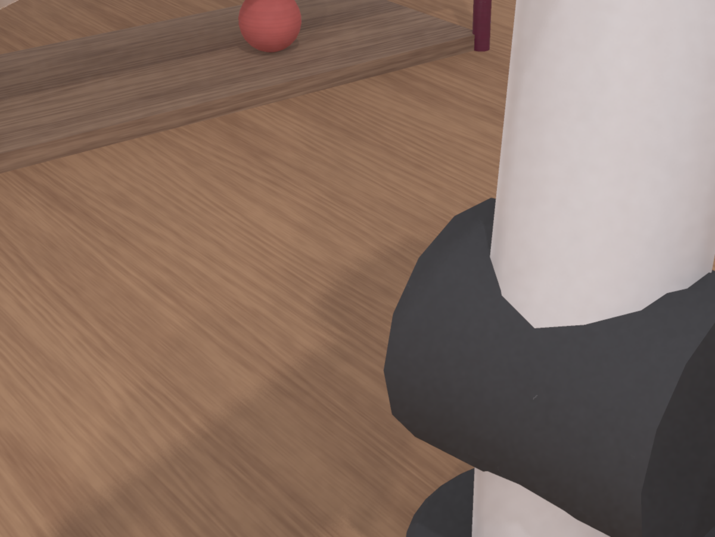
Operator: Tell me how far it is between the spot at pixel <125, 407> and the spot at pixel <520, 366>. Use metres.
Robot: 0.295 meters
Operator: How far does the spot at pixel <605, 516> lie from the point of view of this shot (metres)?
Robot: 0.415 meters
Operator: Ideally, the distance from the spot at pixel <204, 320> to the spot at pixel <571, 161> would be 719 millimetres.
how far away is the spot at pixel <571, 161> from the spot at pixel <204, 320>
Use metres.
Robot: 0.379 meters
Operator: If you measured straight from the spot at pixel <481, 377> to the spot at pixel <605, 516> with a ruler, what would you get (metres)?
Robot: 0.062 meters
